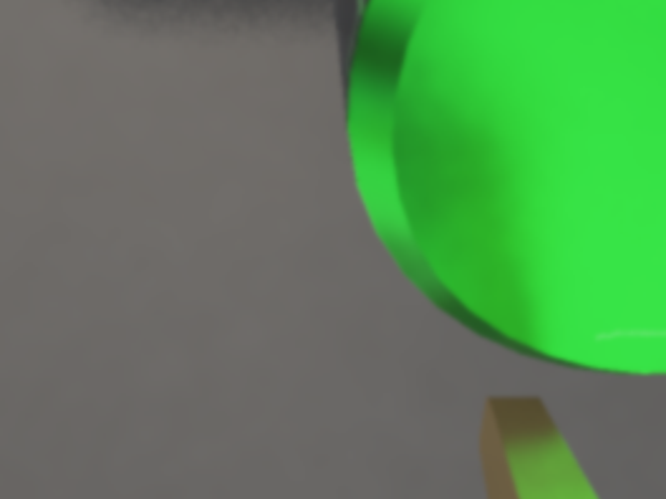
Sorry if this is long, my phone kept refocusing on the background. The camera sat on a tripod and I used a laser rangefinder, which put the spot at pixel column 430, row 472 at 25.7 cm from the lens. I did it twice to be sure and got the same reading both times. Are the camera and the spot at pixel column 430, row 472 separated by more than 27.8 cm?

No

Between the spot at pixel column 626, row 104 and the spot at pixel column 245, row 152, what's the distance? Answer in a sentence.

From the spot at pixel column 626, row 104 to the spot at pixel column 245, row 152 it is 11.8 cm.

